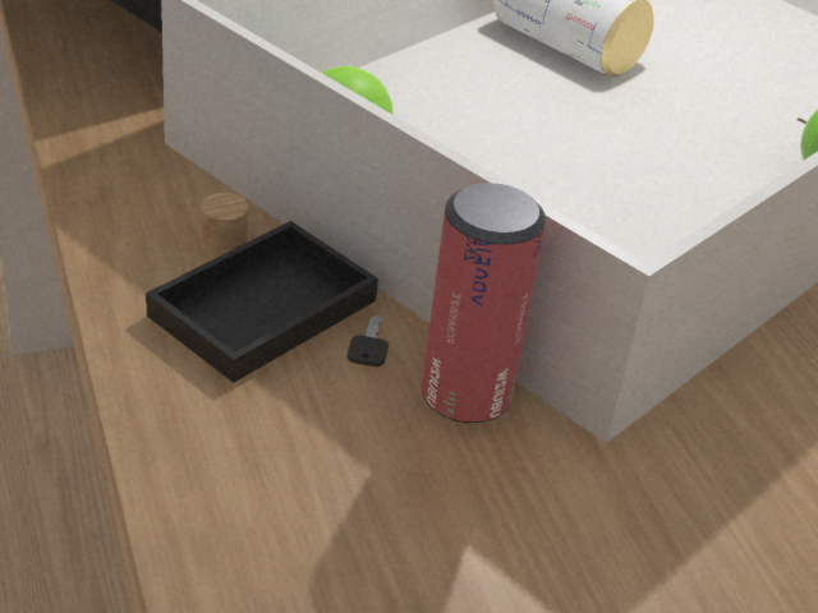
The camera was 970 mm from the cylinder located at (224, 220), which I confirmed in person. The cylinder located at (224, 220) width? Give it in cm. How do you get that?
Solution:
Distance ≈ 97.0 cm (from the question)
Edges: (201, 220), (247, 220)
Apparent span = 247 - 201 = 46 px
Focal length ≈ 1350 px
Real span = distance × apparent span / focal length = 97.0 × 46 / 1350 = 3.3 cm
